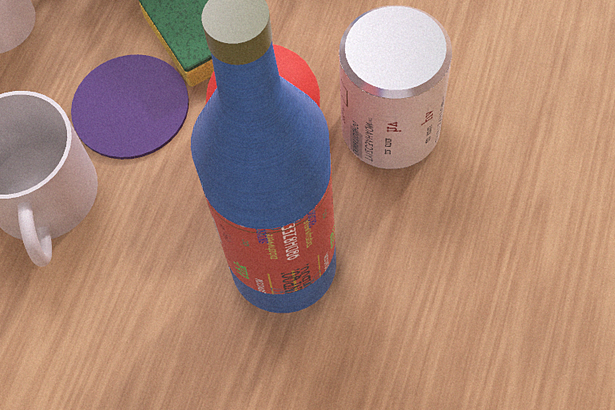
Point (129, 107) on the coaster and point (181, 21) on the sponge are 7.9 centimeters apart.
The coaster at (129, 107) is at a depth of 74.8 centimeters.
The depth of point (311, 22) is 77.8 centimeters.
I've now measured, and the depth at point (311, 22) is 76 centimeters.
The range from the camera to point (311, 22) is 76 centimeters.
